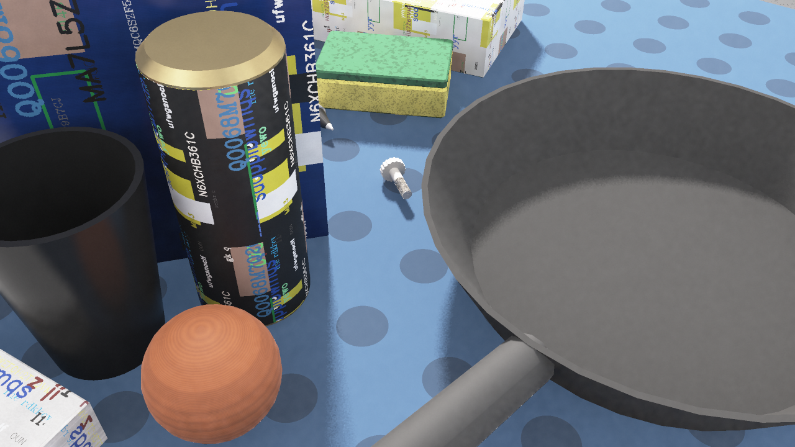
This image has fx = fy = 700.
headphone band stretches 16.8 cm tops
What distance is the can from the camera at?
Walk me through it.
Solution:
Real size ≈ 5.1 cm
Edge pixels: (169, 185), (296, 151)
Size in the image = √((296 - 169)² + (185 - 151)²) = 131 px
Depth = focal length × real size / size in the image = 700 × 5.1 / 131 = 27.3 cm
